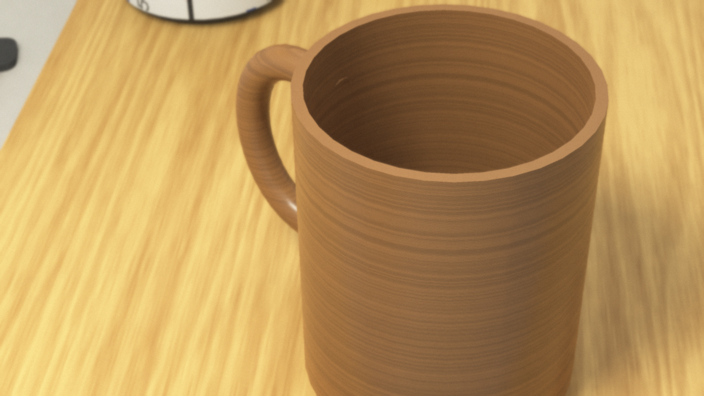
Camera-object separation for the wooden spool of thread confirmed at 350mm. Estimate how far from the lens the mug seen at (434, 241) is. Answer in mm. About 293mm
